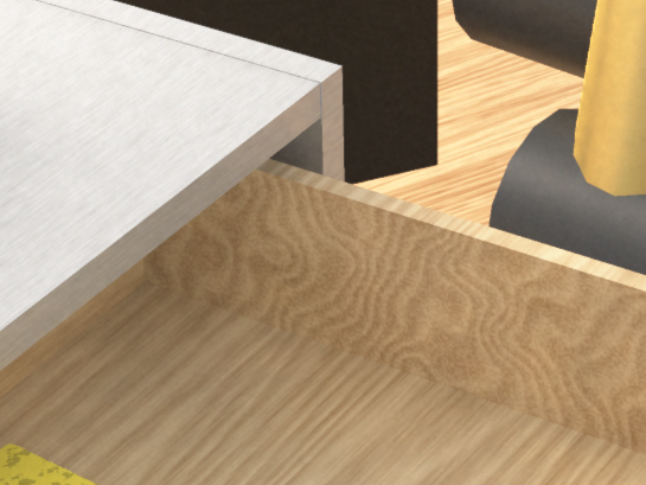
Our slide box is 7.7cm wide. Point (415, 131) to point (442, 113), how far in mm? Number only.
259
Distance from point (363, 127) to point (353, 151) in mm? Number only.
15
